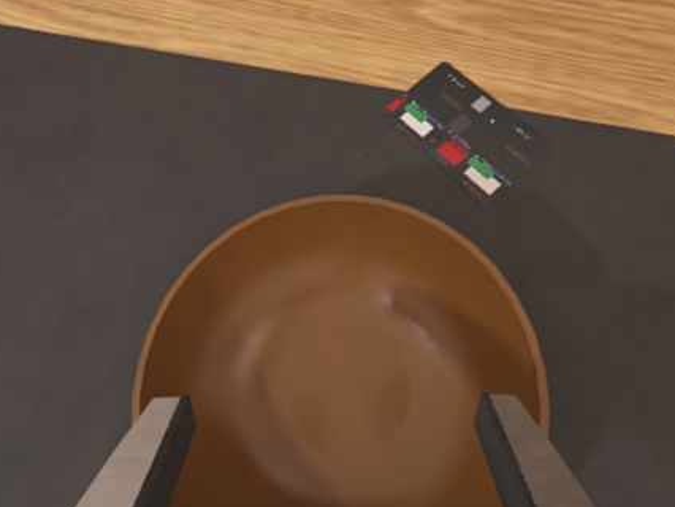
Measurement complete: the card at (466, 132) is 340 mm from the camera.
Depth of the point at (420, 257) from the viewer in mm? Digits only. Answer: 273
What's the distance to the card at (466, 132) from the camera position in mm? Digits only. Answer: 340
